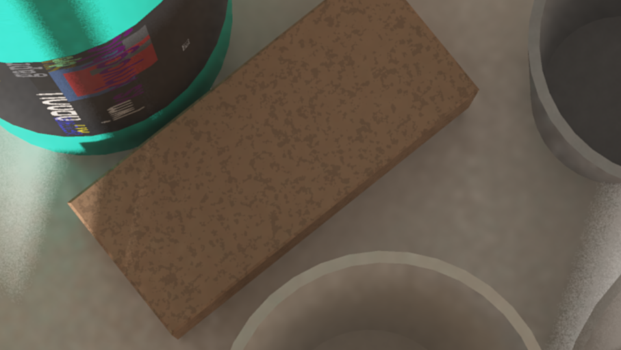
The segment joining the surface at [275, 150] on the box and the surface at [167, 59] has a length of 2.7 inches.
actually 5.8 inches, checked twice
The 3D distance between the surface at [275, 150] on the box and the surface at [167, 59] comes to 5.8 inches.
